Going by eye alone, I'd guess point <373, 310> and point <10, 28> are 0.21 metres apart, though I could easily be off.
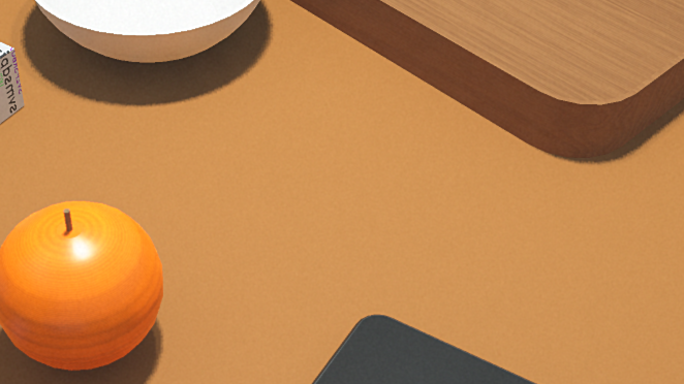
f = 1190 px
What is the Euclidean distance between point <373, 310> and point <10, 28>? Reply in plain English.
Estimated: 0.278 metres.
